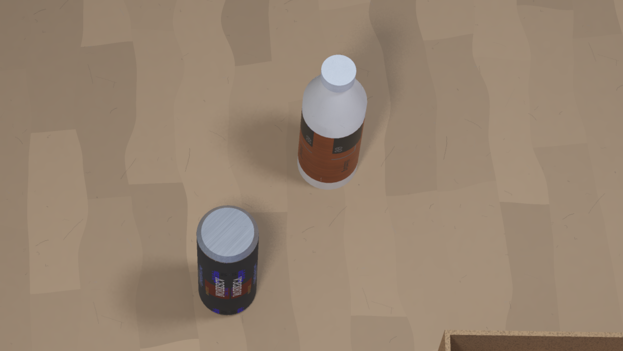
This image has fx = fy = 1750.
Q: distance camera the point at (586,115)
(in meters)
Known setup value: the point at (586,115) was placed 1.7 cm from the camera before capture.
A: It looks closer to 1.7 metres, so I'd double-check that 1.7 cm.
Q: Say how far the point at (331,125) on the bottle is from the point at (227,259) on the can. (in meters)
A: 0.16 metres.
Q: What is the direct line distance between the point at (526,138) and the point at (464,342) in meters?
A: 0.25 metres.
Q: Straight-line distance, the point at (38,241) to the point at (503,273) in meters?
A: 0.43 metres.
